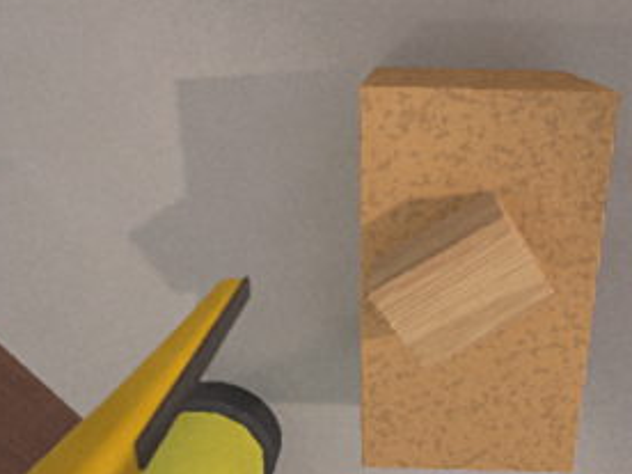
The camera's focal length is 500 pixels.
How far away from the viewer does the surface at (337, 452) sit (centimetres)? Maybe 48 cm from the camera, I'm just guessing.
About 39 cm.
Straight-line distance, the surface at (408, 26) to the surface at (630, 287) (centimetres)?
About 21 cm.
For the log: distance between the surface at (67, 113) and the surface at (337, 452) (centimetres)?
About 28 cm.
